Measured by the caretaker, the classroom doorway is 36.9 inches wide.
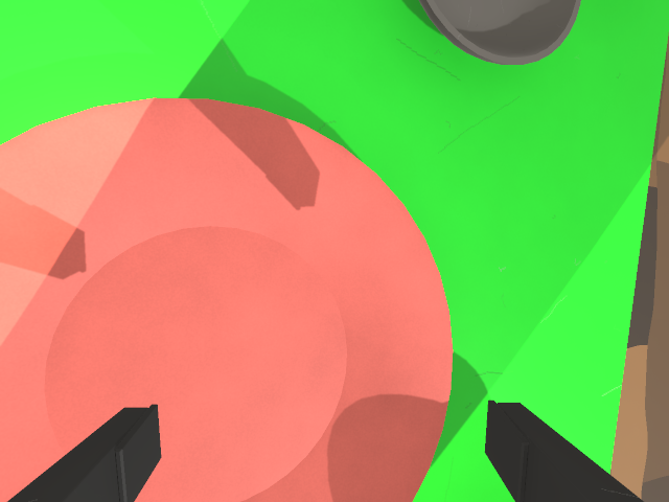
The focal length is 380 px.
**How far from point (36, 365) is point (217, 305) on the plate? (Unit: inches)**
~2.2 inches

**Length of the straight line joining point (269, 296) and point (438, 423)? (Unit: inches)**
~3.3 inches

